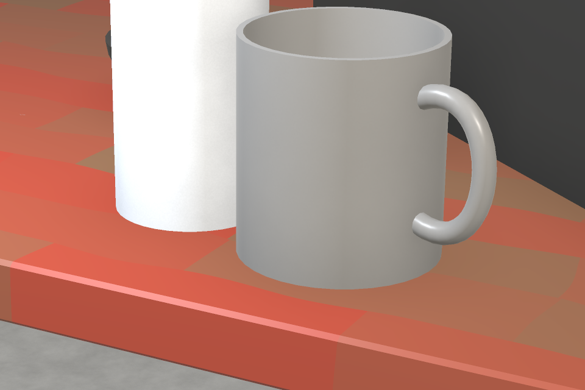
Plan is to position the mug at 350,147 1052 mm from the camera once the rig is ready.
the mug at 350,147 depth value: 638 mm
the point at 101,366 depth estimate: 2704 mm
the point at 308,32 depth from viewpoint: 710 mm
